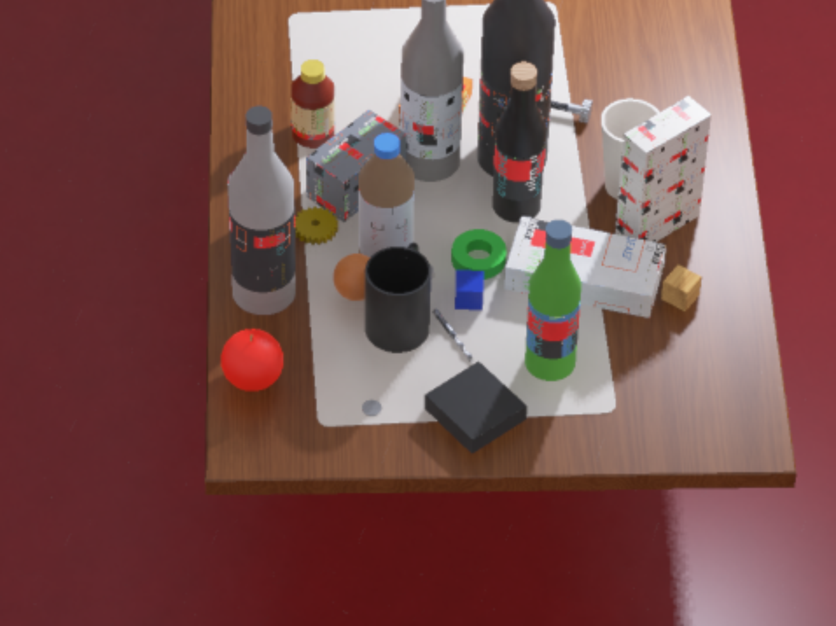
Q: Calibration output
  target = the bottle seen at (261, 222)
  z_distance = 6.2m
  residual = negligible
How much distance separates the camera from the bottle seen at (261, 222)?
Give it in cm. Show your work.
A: Distance from the camera = 620.0 cm (your figure)
There's nothing to calculate: the depth is 620.0 cm.
